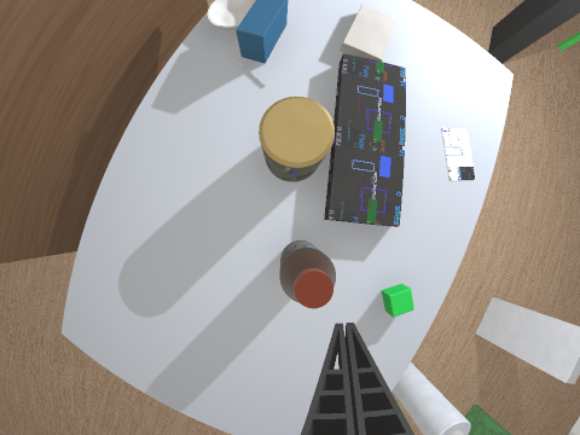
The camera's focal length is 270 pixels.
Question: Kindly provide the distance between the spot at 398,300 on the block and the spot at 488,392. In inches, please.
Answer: About 76.5 in, straight-line.

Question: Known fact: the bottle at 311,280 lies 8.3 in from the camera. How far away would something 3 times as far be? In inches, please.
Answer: Going by the figure you gave, it's 24.9 in.

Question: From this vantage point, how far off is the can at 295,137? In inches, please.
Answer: The depth is 10.3 in.

